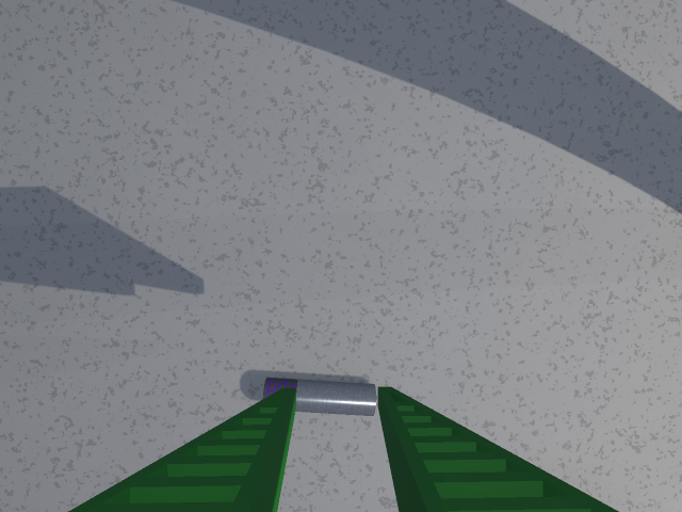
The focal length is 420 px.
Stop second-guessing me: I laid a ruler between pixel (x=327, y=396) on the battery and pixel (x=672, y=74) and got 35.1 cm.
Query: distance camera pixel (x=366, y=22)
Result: 30.7 cm
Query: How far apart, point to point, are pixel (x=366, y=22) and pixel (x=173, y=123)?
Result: 15.8 cm
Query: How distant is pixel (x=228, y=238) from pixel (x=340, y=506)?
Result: 21.8 cm
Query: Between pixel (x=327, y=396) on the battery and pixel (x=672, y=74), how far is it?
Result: 35.1 cm
